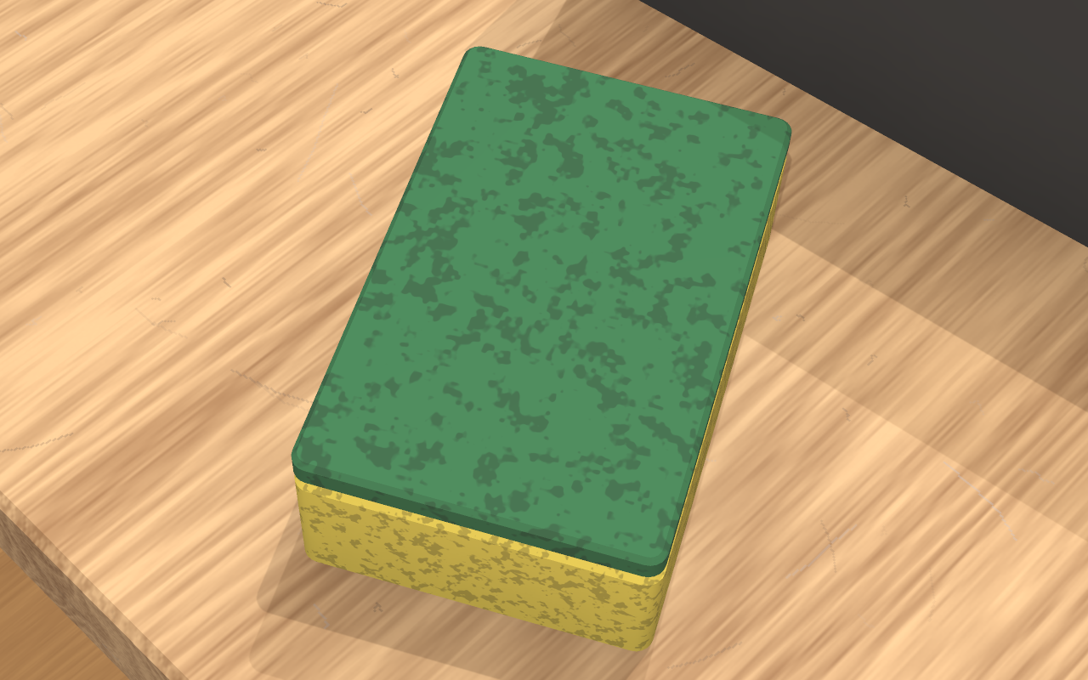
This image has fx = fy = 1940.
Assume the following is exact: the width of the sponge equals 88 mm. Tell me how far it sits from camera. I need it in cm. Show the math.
Real span = 8.8 cm (as stated)
Endpoints: (363, 286), (724, 391)
Span in pixels = sqrt((724 - 363)^2 + (391 - 286)^2) = 376 px
Depth = focal length * real span / span in pixels = 1940 * 8.8 / 376 = 45.4 cm
